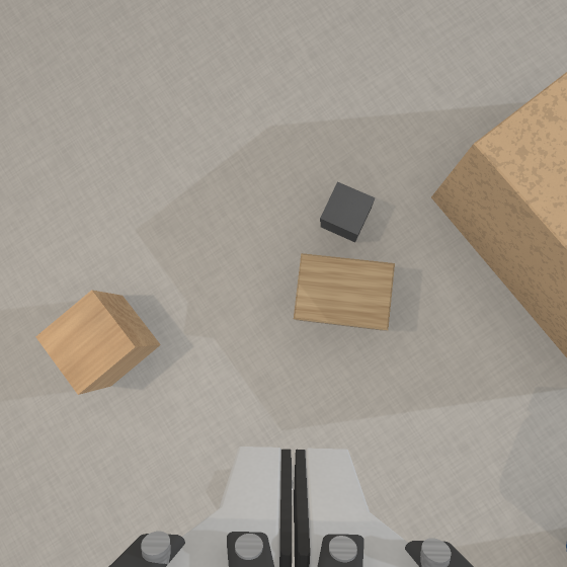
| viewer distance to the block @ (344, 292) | 0.284 m. |
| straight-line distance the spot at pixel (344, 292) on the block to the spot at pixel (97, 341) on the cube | 0.151 m. |
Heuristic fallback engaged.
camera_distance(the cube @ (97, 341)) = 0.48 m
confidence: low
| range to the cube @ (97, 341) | 0.286 m. |
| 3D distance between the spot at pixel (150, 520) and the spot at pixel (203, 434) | 0.066 m. |
